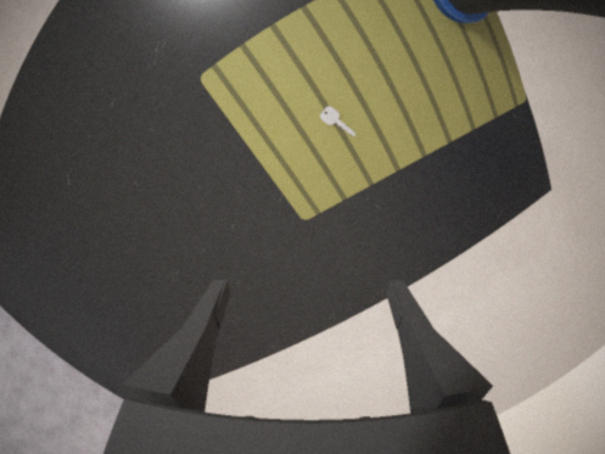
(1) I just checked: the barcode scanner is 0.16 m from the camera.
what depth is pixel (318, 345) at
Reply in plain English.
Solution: The depth of pixel (318, 345) is 1.748 m.
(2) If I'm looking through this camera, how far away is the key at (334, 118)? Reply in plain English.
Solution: The distance from the camera to the key at (334, 118) is 0.379 m.
